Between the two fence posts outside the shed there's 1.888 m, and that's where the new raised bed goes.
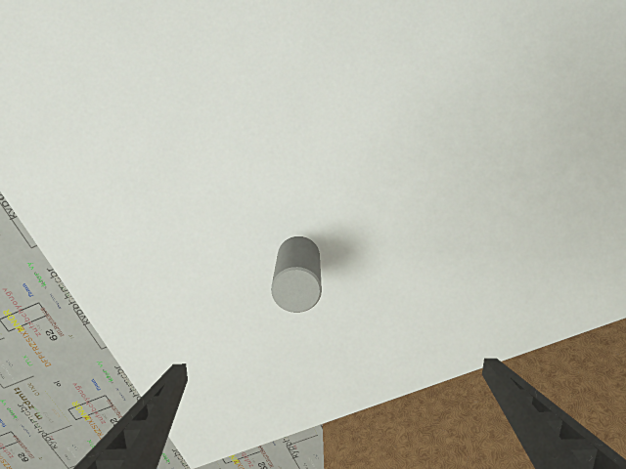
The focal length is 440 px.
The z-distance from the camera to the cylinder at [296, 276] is 0.266 m.
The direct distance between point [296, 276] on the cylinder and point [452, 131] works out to 0.145 m.
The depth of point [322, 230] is 0.318 m.
